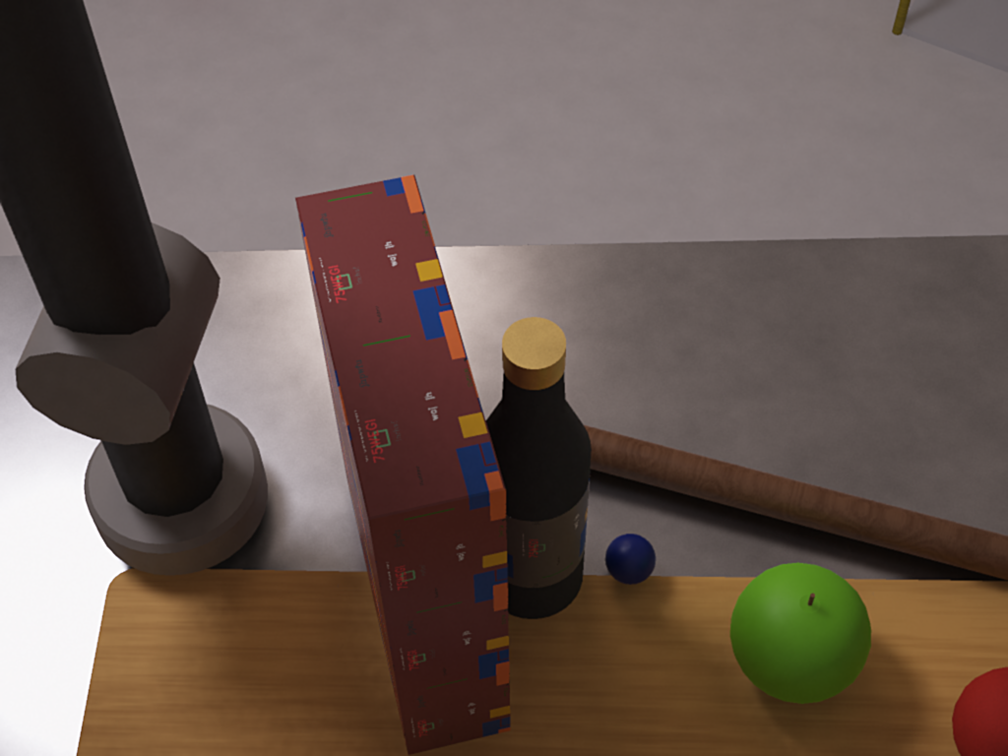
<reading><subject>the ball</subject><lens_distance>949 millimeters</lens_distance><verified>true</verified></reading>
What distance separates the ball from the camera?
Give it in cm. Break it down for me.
Distance ≈ 94.9 cm, as given
No estimate is needed, so the answer is 94.9 cm.
